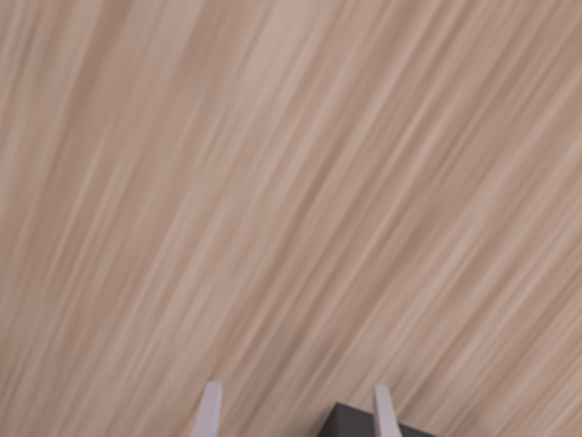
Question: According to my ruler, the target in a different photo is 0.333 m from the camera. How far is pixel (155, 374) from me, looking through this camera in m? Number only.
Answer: 0.172

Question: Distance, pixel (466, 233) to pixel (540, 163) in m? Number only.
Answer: 0.028

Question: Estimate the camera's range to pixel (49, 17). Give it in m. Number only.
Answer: 0.133

